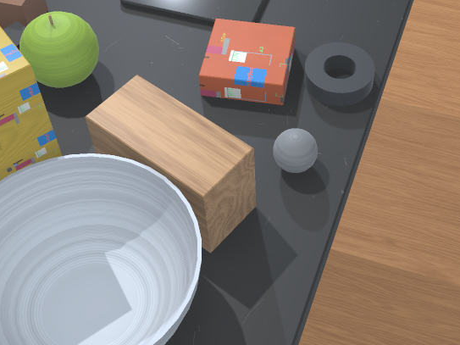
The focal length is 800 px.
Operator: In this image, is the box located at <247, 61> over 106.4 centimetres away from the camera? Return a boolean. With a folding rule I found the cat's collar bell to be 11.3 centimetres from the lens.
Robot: false
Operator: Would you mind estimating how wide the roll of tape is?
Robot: 6.6 centimetres
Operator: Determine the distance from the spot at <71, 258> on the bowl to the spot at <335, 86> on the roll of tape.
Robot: 28.7 centimetres
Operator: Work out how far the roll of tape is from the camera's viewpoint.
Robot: 76.3 centimetres
